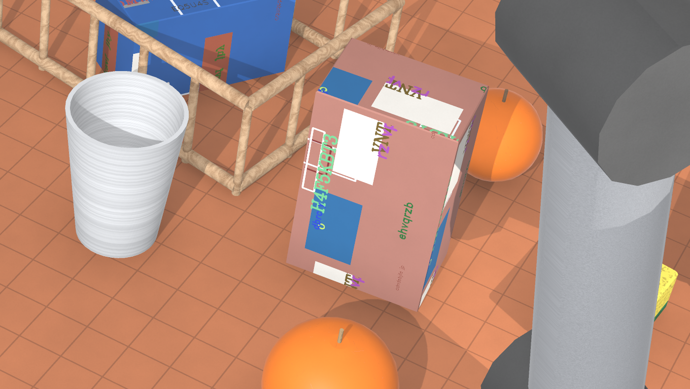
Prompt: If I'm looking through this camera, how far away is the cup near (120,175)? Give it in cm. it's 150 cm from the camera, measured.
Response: 150 cm

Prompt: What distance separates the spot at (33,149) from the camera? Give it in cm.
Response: 166 cm

